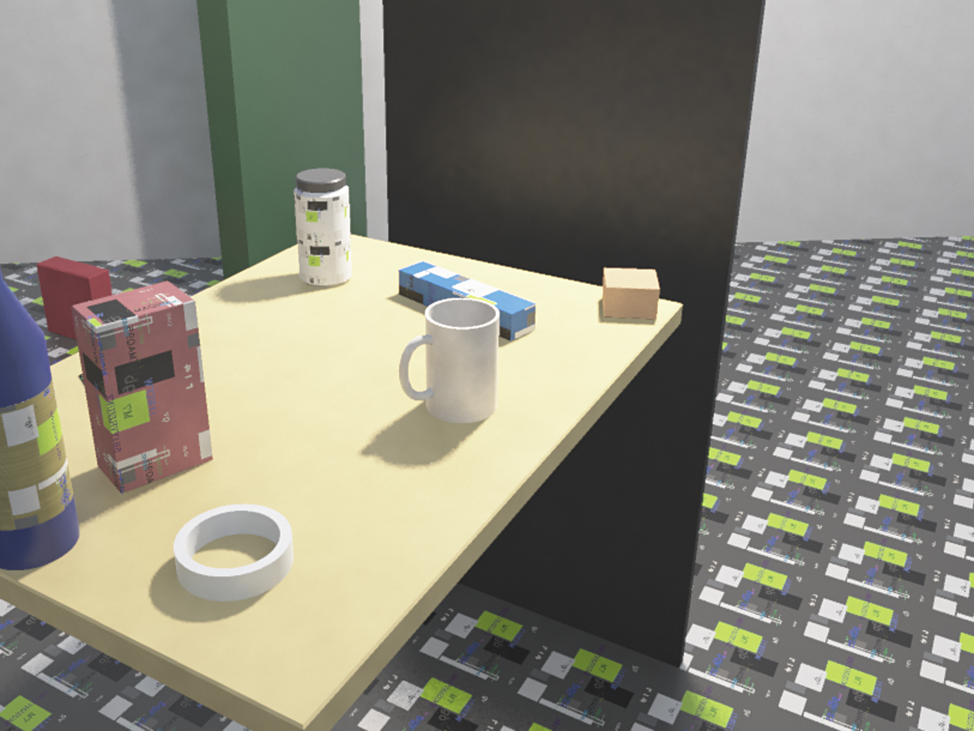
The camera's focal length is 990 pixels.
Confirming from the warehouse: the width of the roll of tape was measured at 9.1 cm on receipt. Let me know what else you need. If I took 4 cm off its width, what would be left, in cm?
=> 5.1
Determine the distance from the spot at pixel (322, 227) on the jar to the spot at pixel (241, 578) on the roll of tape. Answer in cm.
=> 61.9
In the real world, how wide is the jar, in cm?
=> 6.9
